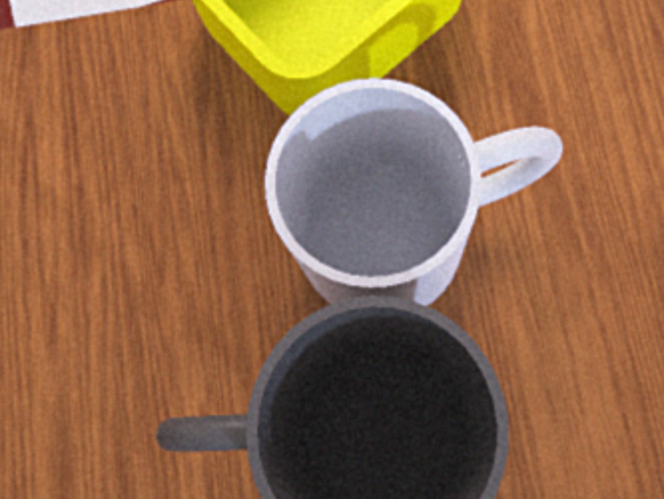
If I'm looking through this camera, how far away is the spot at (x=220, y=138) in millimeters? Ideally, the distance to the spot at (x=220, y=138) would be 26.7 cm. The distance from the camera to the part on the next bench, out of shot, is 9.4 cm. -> approx. 363mm
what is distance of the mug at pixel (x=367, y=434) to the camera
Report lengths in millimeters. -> approx. 329mm
